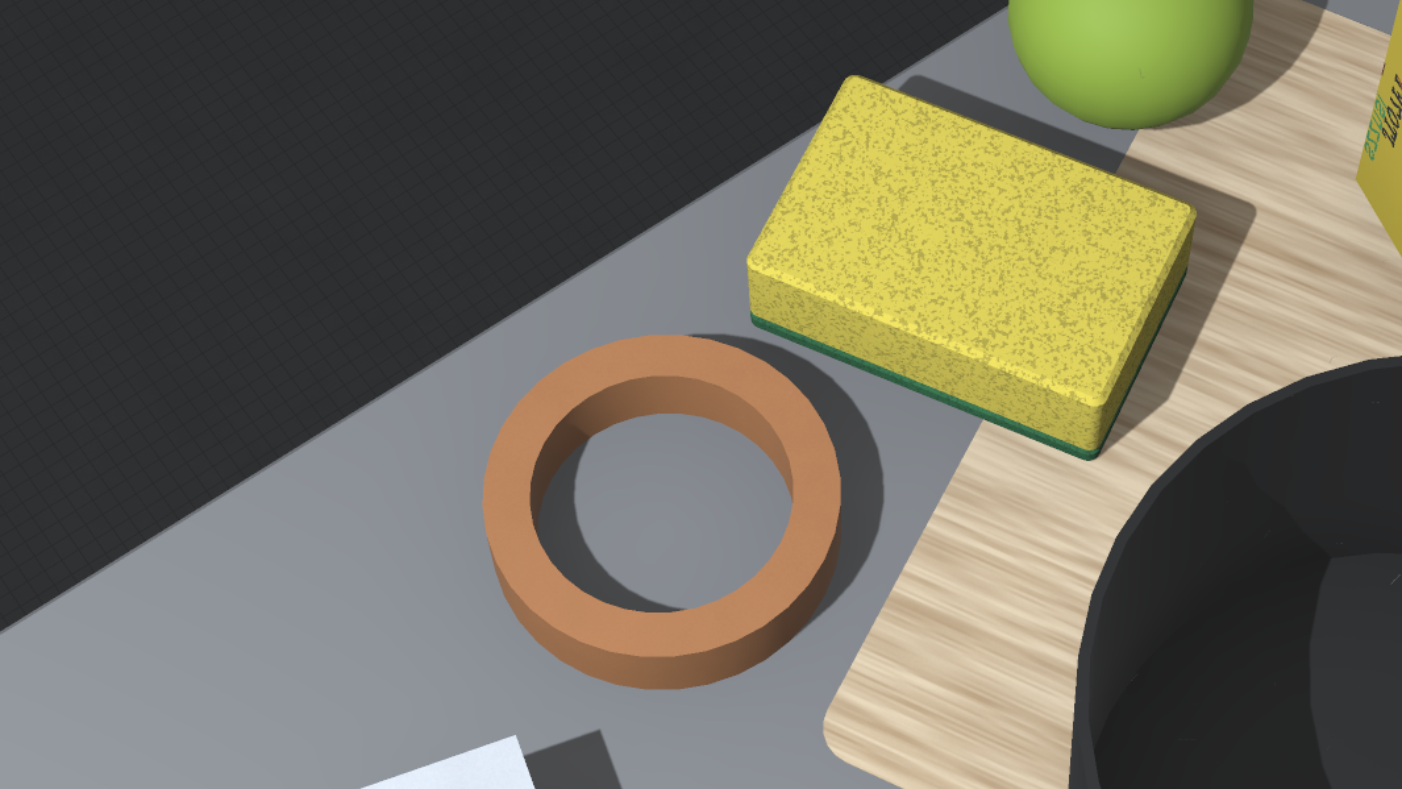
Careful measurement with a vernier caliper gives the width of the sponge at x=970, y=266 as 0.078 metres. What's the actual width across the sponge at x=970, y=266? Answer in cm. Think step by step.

Real size ≈ 7.8 cm (as stated)
No estimate is needed, so the answer is 7.8 cm.
